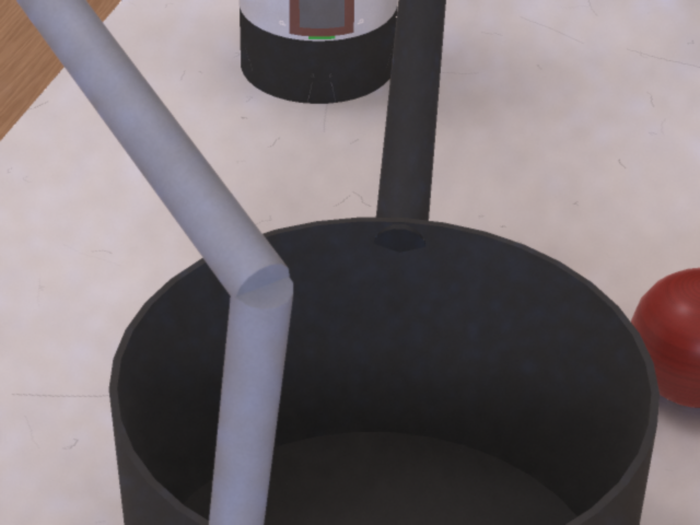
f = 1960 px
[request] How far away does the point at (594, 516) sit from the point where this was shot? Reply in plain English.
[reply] I'd say 65.9 cm.
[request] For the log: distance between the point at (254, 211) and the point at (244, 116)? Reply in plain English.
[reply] 9 cm or so.
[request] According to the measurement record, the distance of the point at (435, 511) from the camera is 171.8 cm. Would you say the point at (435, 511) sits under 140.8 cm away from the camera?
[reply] no
